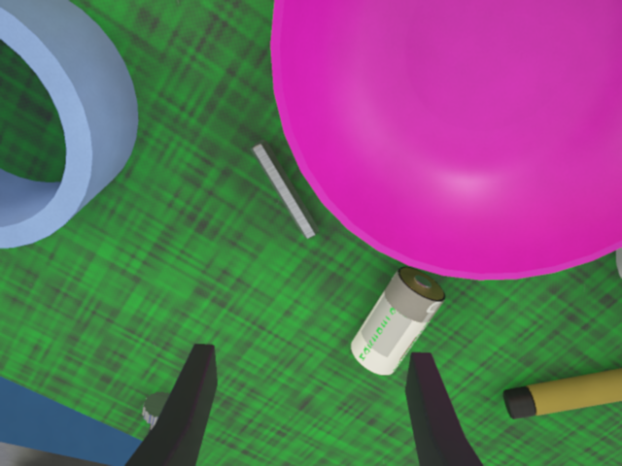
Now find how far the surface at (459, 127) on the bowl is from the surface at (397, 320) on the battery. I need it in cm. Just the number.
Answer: 9
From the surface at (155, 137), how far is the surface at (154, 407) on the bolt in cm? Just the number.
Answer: 15
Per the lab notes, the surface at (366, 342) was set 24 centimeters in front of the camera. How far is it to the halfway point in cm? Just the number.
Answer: 12
